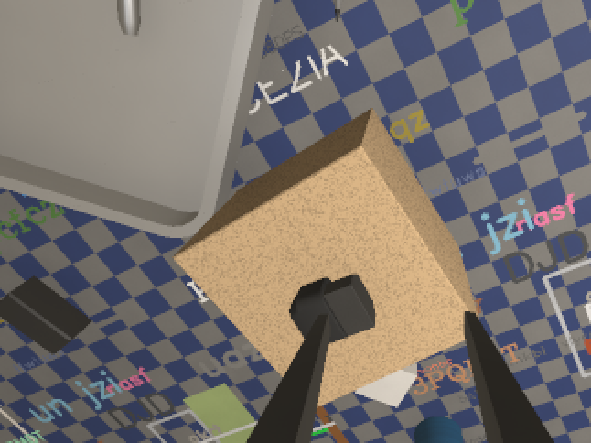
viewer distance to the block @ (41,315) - 33.2cm.
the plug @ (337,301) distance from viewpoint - 17.6cm.
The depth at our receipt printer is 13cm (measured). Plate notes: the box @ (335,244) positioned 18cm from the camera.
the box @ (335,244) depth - 18cm.
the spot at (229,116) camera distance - 22.9cm.
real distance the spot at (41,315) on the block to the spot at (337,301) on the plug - 23.7cm.
